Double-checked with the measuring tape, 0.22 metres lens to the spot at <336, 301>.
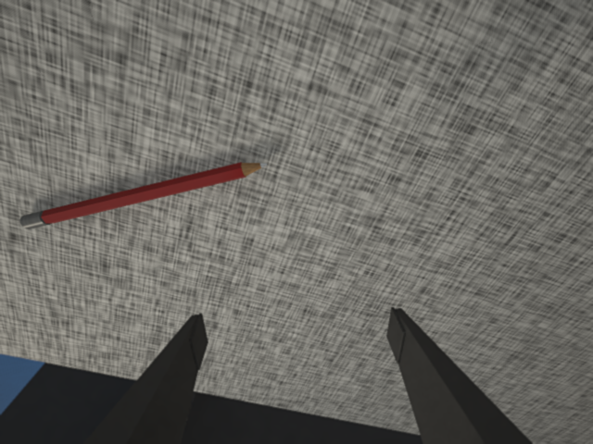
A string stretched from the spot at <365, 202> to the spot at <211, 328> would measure 0.162 metres.
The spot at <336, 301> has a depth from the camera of 0.22 metres.
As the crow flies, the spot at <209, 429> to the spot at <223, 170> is 0.623 metres.
